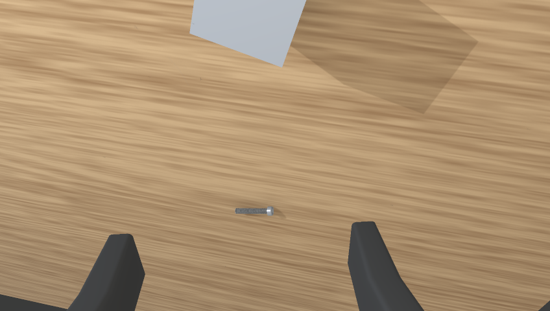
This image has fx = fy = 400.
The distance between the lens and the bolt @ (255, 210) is 0.407m.
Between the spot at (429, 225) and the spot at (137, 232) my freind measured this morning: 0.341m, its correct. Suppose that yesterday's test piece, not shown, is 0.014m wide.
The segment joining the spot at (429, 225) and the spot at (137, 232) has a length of 0.341m.
